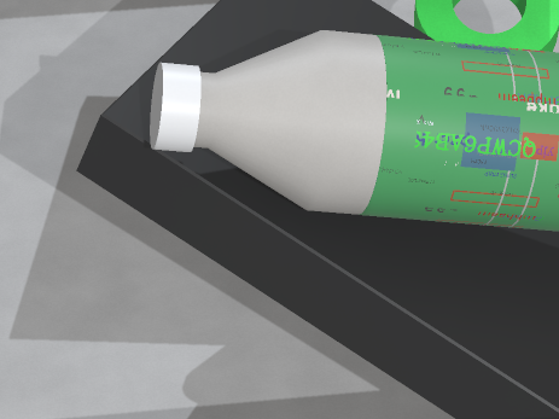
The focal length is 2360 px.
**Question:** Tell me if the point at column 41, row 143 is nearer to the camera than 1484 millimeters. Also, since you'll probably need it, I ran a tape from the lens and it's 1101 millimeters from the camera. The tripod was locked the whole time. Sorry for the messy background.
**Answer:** yep

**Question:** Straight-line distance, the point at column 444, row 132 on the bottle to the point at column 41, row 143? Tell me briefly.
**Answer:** I get 347 millimeters.

